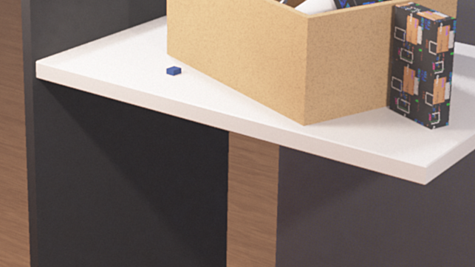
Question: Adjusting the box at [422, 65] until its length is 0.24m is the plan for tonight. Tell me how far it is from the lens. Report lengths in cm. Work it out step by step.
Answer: True size ~ 17.8 cm
Edges: (418, 123), (426, 7)
Size in pixels = sqrt((426 - 418)**2 + (123 - 7)**2) = 116 px
Focal length ~ 1260 px
Depth = focal length * true size / size in pixels = 1260 * 17.8 / 116 = 193.3 cm
